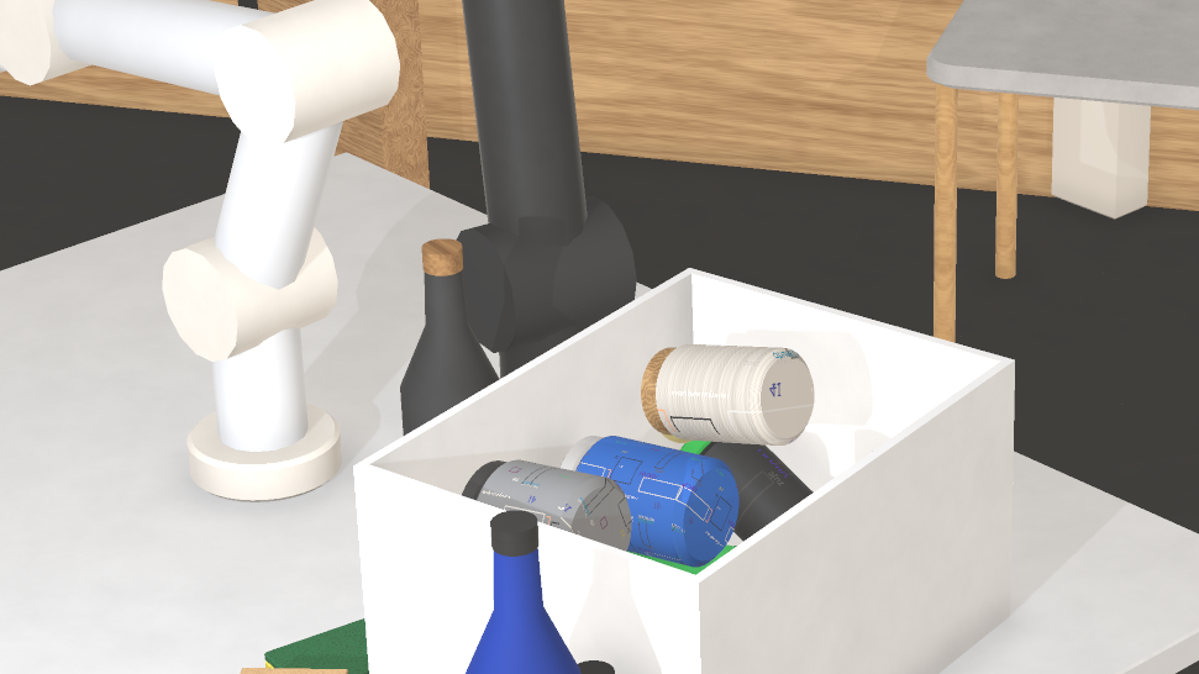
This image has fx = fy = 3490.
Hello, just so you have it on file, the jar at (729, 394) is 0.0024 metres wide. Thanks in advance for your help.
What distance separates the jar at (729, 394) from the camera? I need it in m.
2.55 metres.
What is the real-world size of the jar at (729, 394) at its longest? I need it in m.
0.13 metres.
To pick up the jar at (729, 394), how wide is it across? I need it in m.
That 0.0024 metres doesn't fit this picture. I'd estimate 0.07 metres.
